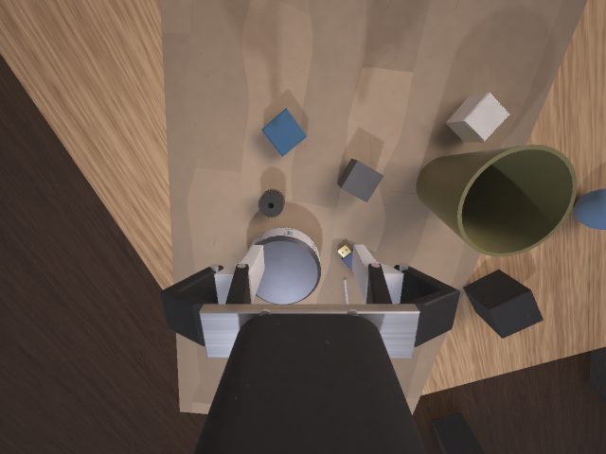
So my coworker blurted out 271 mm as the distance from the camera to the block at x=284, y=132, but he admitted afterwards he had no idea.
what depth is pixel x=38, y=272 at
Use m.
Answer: The camera is 1.241 m from pixel x=38, y=272.
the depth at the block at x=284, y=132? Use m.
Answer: It's 0.227 m away.
